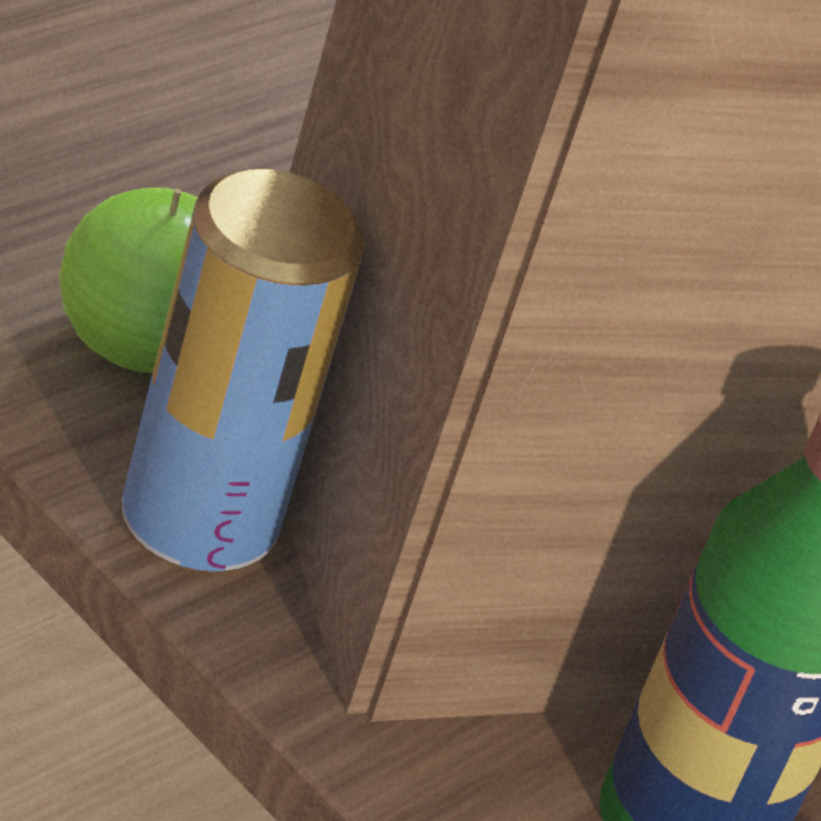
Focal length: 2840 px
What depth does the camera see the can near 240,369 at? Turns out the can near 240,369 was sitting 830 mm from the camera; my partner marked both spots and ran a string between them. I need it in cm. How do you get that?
Distance = 83.0 cm (as stated)
Answer: 83.0 cm
